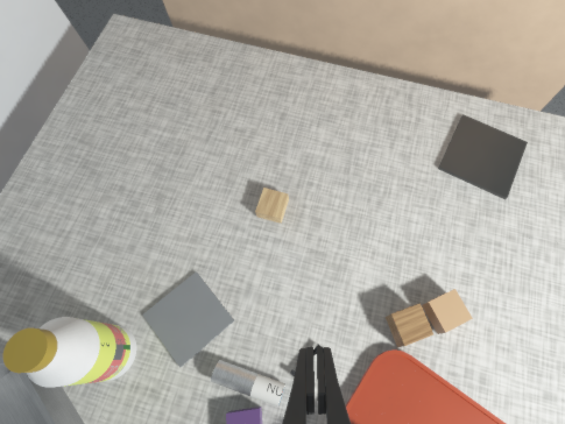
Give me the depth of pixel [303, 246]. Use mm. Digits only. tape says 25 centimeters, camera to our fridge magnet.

451

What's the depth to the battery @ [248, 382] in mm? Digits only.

387

